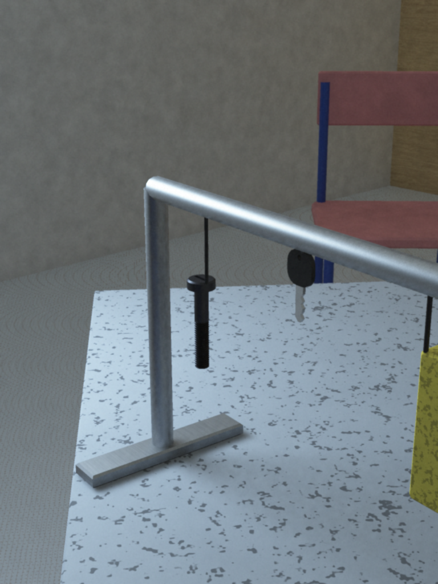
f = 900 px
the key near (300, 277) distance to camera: 60.7 centimeters
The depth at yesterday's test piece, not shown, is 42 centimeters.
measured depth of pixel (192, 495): 75 centimeters
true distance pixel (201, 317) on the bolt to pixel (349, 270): 294.3 centimeters
